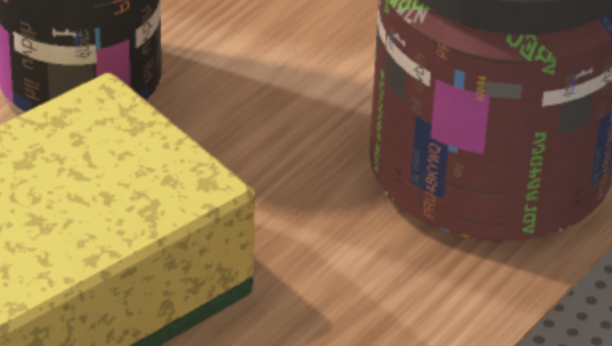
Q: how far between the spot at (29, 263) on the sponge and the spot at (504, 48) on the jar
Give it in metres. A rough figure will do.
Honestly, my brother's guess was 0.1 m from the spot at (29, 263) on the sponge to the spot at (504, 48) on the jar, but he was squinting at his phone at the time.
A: Straight line: 0.14 m.
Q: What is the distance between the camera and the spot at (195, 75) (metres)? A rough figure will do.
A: 0.74 m from the camera.
